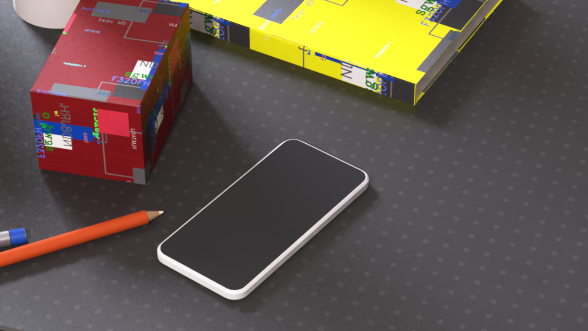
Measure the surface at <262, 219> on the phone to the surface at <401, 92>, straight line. 0.17 m
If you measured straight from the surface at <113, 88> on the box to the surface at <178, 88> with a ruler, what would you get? 0.09 m
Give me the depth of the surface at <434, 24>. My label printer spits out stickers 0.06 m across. 1.42 m
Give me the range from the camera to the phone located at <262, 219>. 1.27 m
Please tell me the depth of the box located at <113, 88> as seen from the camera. 1.27 m
